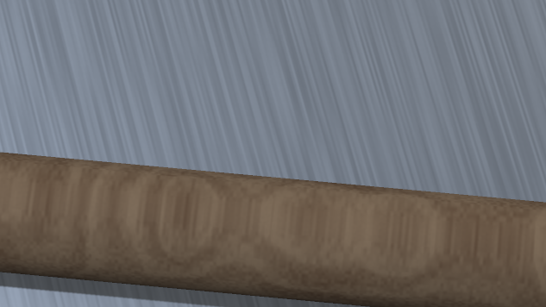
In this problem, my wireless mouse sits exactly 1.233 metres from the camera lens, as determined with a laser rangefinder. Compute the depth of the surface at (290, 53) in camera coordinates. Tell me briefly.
I'd say 0.517 metres.

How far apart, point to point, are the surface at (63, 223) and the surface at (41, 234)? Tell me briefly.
Straight line: 0.005 metres.

